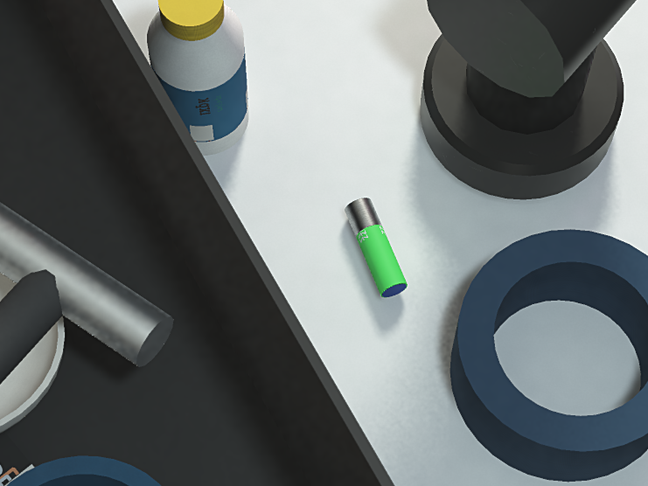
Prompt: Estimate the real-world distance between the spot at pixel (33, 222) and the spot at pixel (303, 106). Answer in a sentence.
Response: I'd say 15.2 cm.

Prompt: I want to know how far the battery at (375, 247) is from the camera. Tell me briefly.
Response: Roughly 85.3 cm from the viewpoint.

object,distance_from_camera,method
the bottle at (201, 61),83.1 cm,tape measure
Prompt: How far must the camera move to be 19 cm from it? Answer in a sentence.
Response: That comes to 64.1 cm.

